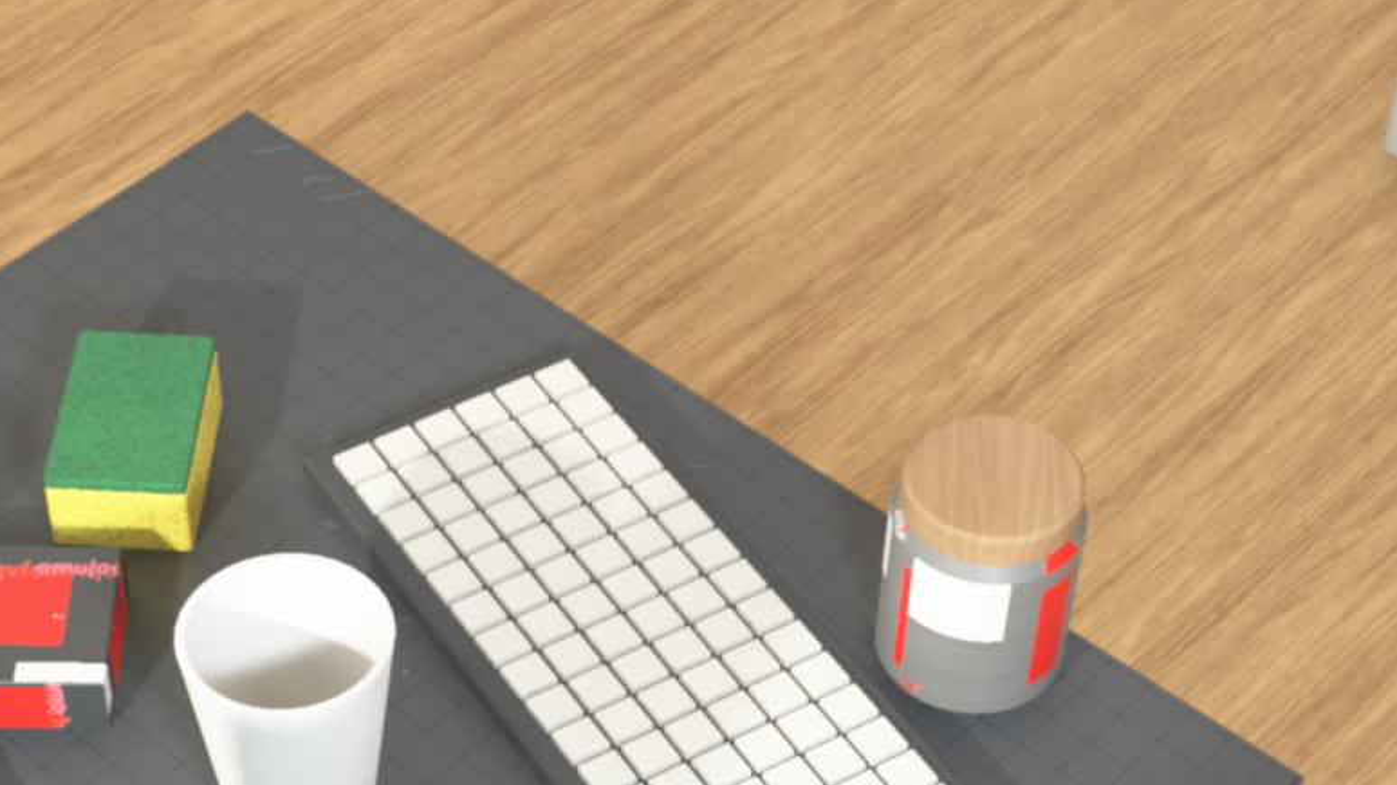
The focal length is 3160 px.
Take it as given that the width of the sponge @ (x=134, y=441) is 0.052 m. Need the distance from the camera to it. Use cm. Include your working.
Actual span ≈ 5.2 cm (as stated)
Opposite edges: (57, 425), (209, 455)
Span in the image = √((209 − 57)² + (455 − 425)²) = 155 px
Depth = focal length × actual span ÷ span in the image = 3160 × 5.2 ÷ 155 = 106.0 cm
